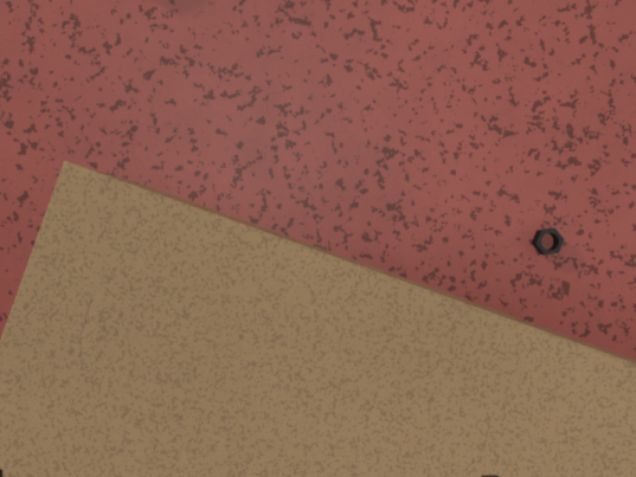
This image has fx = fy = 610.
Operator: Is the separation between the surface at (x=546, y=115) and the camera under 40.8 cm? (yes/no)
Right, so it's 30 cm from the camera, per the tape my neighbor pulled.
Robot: yes
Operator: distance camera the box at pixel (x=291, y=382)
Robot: 18.7 cm from the camera.
